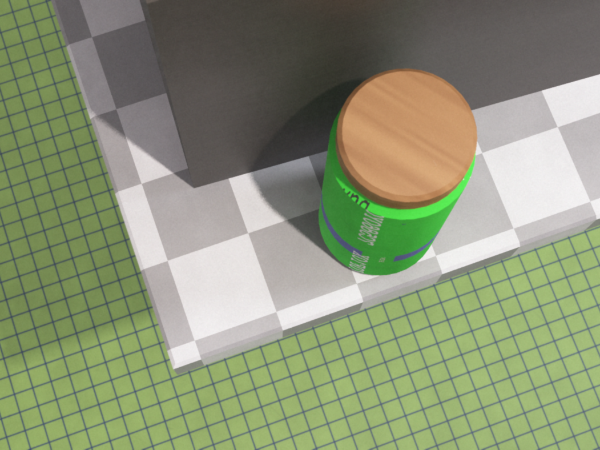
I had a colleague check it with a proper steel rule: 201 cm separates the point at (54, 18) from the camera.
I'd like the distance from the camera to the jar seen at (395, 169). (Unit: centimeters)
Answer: 54.8 cm
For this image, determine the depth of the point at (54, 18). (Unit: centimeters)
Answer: 201 cm
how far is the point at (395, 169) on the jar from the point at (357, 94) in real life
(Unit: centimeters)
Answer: 4.4 cm
